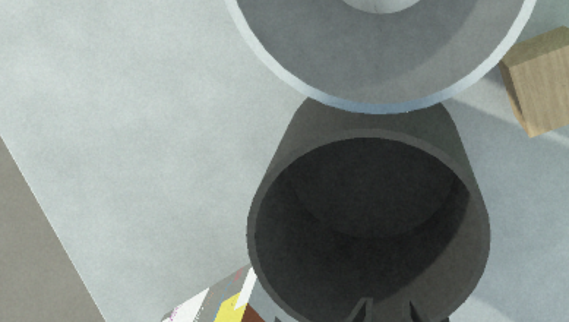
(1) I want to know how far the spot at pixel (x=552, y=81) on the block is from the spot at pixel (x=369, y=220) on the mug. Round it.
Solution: Between the spot at pixel (x=552, y=81) on the block and the spot at pixel (x=369, y=220) on the mug, the distance is 11 cm.
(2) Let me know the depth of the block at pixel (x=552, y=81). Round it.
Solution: The block at pixel (x=552, y=81) has a depth from the camera of 21 cm.
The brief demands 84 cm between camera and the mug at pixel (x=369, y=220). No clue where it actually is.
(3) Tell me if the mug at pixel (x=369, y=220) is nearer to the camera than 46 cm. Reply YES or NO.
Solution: YES
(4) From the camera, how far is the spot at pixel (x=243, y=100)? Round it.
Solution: Seen from the camera, the spot at pixel (x=243, y=100) lies at a depth of 27 cm.
